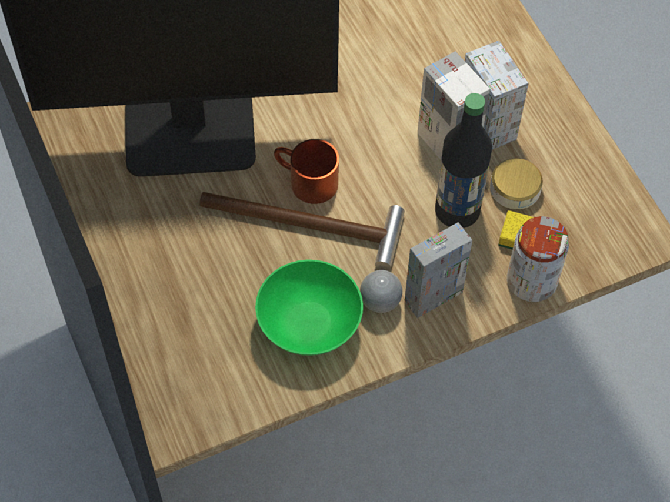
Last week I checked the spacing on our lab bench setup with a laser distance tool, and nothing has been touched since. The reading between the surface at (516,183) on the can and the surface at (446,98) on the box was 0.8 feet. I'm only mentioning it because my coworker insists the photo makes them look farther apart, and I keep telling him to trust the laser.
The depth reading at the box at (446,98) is 9.1 feet.
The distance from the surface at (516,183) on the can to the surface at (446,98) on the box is 0.8 feet.
